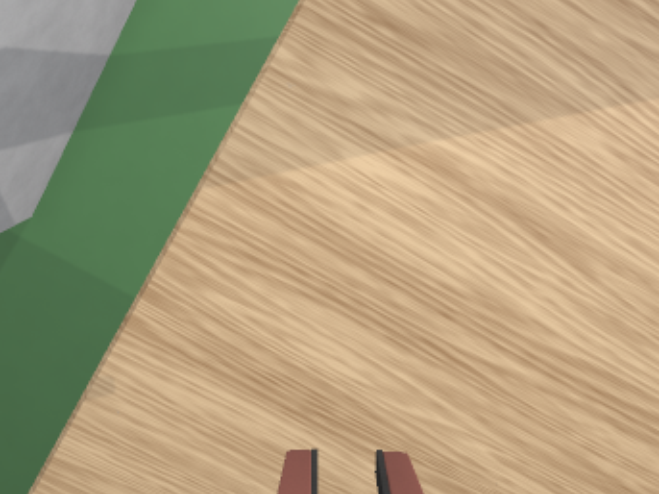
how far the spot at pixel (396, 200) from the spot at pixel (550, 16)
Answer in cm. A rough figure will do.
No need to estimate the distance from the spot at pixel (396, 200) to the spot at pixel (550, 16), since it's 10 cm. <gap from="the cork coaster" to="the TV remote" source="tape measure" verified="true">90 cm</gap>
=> 10 cm
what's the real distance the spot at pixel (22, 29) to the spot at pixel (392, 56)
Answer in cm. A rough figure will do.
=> Approx. 82 cm
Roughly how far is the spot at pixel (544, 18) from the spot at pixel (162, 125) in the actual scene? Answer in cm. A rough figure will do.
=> Approx. 120 cm
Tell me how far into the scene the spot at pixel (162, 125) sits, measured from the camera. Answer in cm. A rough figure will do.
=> Approx. 132 cm
